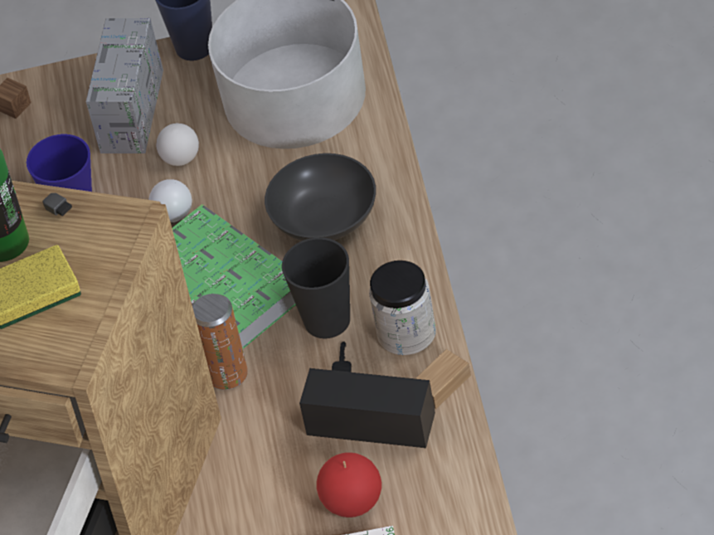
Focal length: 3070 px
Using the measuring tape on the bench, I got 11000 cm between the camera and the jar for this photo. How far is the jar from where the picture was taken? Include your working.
11000 cm can't be right, so I'll go by the picture.
Real size ≈ 7.3 cm
Edges: (372, 313), (431, 301)
Size in the image = sqrt((431 - 372)^2 + (313 - 301)^2) = 60 px
Depth = focal length * real size / size in the image = 3070 * 7.3 / 60 = 373.5 cm
